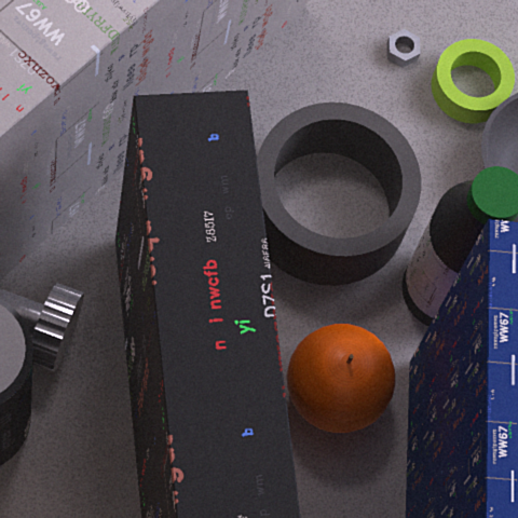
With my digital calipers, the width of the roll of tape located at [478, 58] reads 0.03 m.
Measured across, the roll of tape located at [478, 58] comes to 0.03 m.
